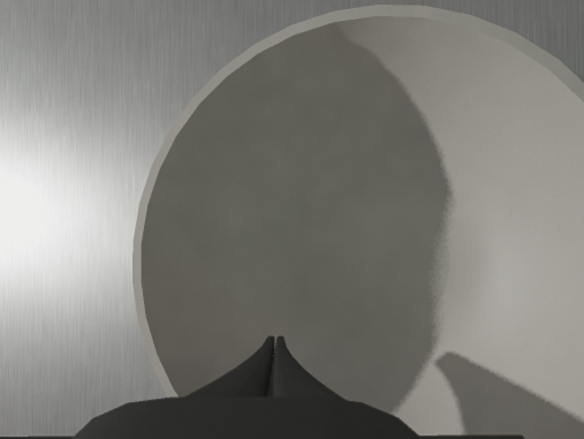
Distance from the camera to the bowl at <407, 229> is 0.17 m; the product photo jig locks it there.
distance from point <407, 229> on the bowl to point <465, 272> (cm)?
approximately 3.1 centimetres
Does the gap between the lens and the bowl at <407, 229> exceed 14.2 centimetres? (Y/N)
Y
